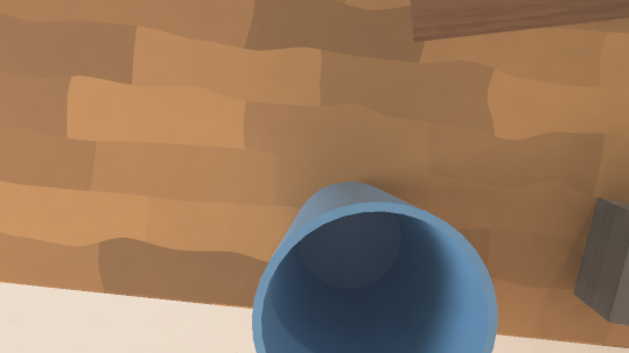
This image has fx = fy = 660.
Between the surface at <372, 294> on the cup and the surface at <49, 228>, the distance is 156 millimetres.
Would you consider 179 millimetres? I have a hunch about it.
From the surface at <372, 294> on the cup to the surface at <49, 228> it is 156 millimetres.
